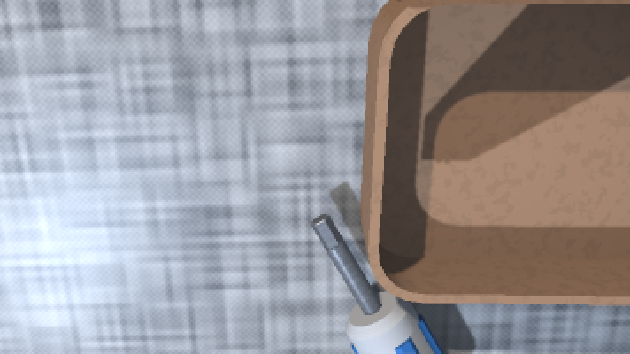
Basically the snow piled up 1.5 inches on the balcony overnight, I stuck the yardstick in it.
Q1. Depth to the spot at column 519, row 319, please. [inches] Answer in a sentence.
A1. The spot at column 519, row 319 is at a depth of 10.2 inches.

